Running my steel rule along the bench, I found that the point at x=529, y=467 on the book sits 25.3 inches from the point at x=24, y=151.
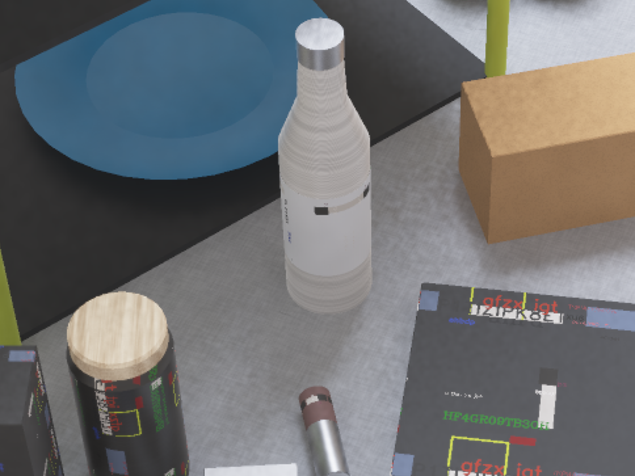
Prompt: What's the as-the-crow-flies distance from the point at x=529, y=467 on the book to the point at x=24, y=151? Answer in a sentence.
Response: The 3D distance between the point at x=529, y=467 on the book and the point at x=24, y=151 comes to 25.3 inches.

